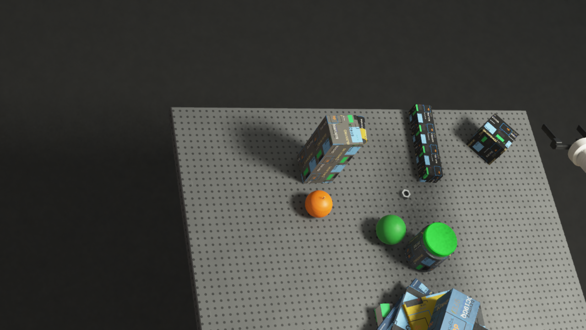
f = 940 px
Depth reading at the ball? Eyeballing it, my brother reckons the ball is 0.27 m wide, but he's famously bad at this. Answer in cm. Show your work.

True size ≈ 6.5 cm
Edges: (376, 229), (405, 229)
Apparent size = 405 − 376 = 29 px
Depth = focal length × true size / apparent size = 940 × 6.5 / 29 = 210.7 cm
